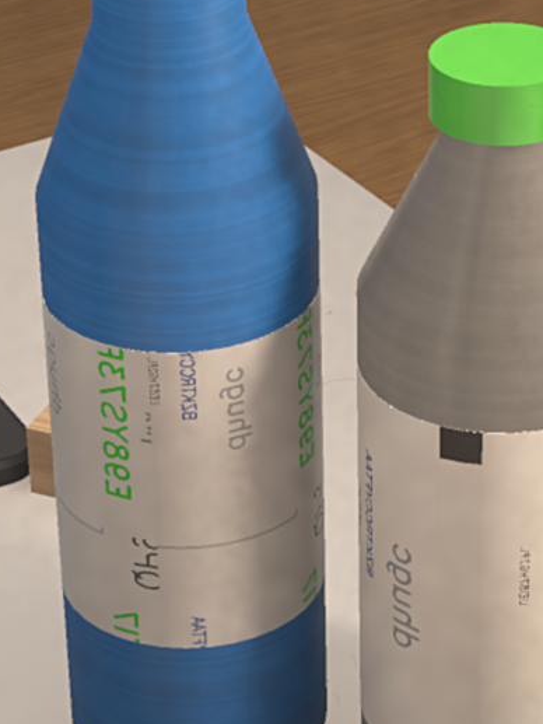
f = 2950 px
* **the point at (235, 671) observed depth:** 65.3 centimetres.
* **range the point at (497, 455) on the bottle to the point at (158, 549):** 8 centimetres.
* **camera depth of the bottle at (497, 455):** 60.3 centimetres.
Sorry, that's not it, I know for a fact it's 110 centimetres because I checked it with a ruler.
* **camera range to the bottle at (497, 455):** 110 centimetres.
